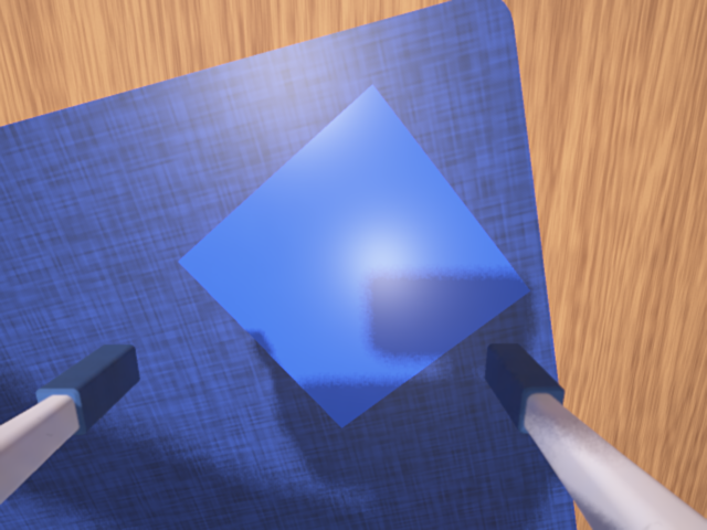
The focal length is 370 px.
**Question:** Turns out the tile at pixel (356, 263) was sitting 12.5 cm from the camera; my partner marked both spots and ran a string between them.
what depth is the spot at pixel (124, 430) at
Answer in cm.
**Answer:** approximately 15 cm

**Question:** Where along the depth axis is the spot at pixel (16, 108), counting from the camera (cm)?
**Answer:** approximately 12.1 cm

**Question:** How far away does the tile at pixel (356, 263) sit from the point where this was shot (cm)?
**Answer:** 12.5 cm

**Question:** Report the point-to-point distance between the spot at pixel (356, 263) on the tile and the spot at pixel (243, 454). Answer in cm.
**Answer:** approximately 9.6 cm

